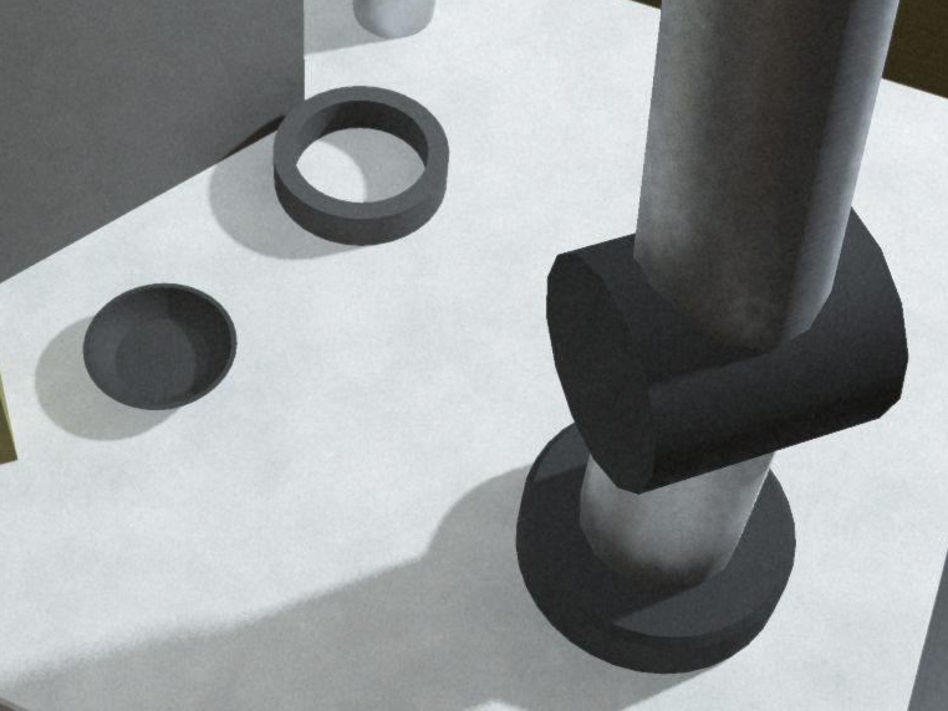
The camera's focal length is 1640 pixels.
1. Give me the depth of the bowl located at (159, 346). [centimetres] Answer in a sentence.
The distance from the camera to the bowl located at (159, 346) is 86.3 cm.
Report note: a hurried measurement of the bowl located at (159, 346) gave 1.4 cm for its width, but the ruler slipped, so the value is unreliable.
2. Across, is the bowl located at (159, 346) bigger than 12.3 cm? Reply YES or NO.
NO
